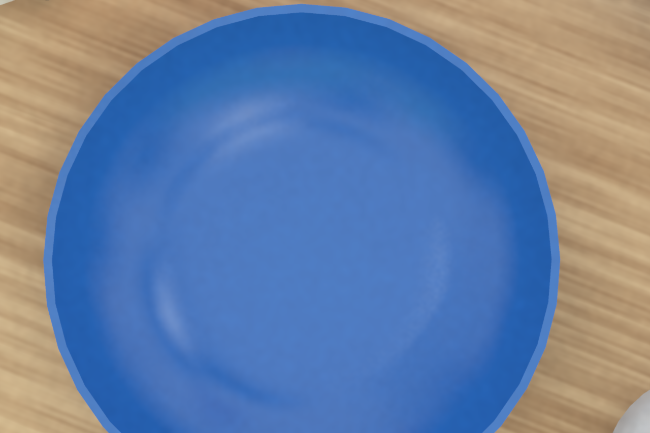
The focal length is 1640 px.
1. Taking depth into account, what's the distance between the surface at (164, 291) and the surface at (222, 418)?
Approximately 5.1 cm.
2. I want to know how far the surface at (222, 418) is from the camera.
Its depth is about 59.1 cm.
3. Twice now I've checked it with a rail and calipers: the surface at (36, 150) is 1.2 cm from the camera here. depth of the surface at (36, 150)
Roughly 60.9 cm. The 1.2 cm figure must have the wrong number or unit.
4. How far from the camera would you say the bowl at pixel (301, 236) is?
Around 60.4 cm.
